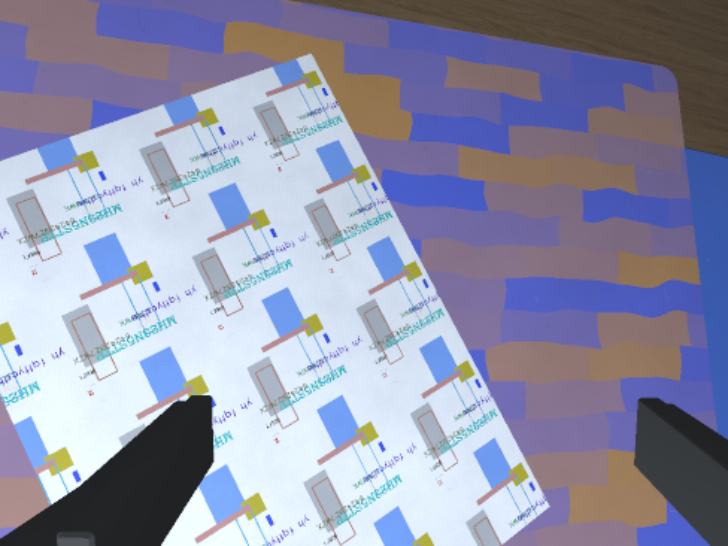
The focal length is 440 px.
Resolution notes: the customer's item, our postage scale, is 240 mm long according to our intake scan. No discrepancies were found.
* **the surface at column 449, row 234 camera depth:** 262 mm
